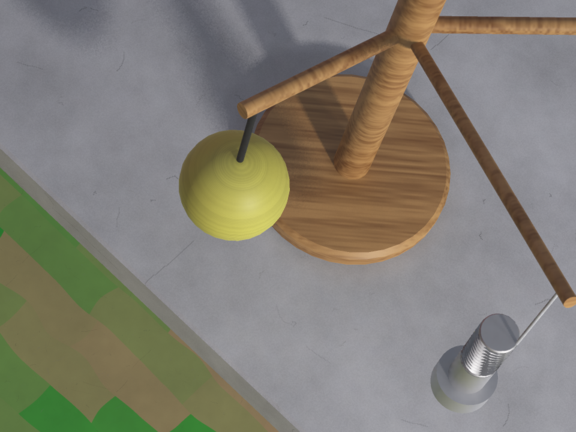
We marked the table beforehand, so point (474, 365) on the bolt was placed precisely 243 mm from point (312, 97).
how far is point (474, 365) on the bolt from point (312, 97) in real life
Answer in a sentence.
I get 243 mm.

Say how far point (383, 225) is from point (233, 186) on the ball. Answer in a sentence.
I get 146 mm.

